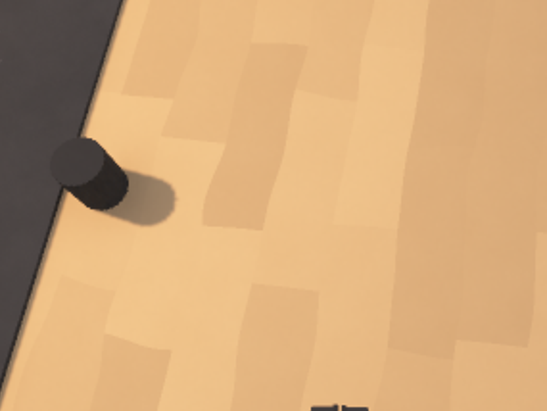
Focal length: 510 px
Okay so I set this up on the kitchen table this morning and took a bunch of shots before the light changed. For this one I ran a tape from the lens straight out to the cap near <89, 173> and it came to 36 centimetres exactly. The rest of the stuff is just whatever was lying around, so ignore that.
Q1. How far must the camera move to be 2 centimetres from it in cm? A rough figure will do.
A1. 34 centimetres

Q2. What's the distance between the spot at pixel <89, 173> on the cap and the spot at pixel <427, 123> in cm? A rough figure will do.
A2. approximately 23 centimetres

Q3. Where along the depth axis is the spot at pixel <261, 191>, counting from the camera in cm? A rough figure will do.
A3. approximately 37 centimetres

